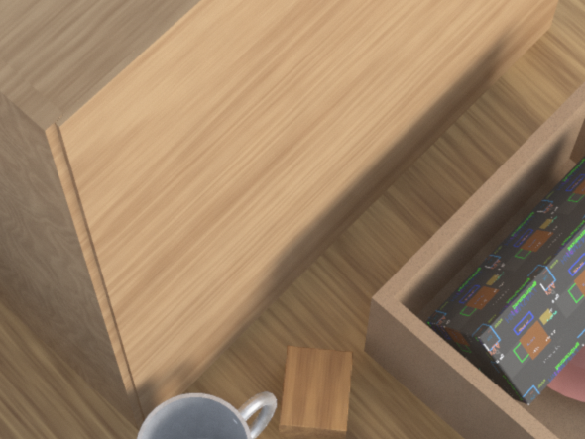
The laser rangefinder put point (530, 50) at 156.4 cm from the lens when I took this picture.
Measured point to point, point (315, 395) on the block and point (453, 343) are 13.1 cm apart.
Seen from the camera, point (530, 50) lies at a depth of 156.4 cm.
